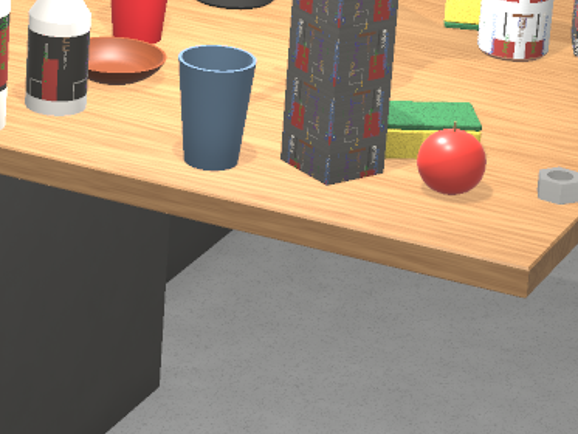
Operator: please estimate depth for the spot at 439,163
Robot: 2.98 m
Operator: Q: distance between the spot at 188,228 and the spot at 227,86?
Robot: 1.41 m
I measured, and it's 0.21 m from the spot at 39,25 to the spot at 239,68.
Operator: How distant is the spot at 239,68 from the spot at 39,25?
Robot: 0.21 m
